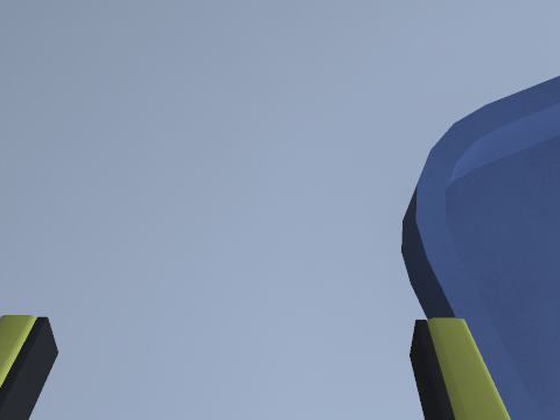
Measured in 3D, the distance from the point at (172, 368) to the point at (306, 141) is 74 mm.
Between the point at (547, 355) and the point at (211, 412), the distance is 86 mm.
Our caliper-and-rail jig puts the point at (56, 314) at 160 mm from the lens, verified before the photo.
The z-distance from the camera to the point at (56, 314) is 160 mm.
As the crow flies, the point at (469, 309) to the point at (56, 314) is 110 mm.
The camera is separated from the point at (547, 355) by 143 mm.
